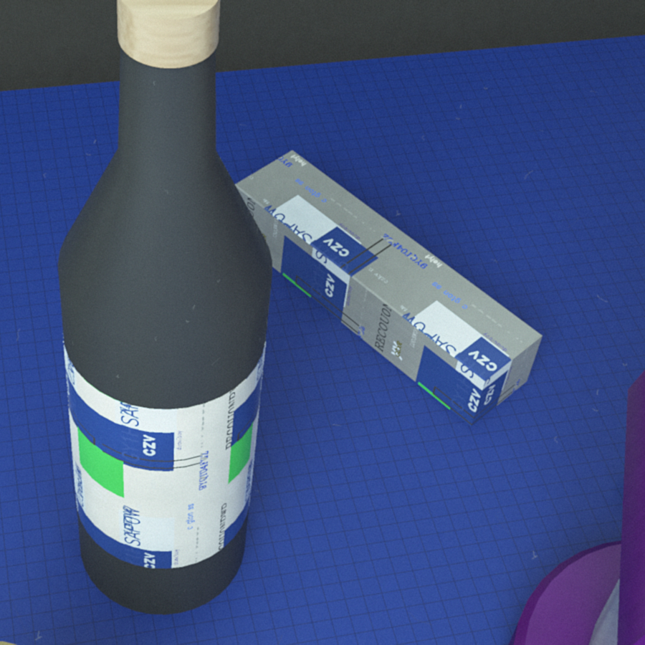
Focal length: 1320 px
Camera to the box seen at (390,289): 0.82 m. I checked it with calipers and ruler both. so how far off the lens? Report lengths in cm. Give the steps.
Depth = 82.0 cm (from the question)
Answer: 82.0 cm
